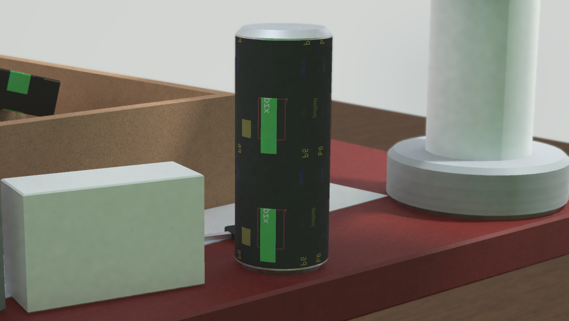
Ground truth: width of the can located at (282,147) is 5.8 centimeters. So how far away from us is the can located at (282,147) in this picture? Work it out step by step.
Real size ≈ 5.8 cm (as stated)
Endpoints: (235, 149), (330, 149)
Size in pixels = 330 − 235 = 95 px
Focal length ≈ 1100 px
Distance = focal length × real size / size in pixels = 1100 × 5.8 / 95 = 67.2 cm
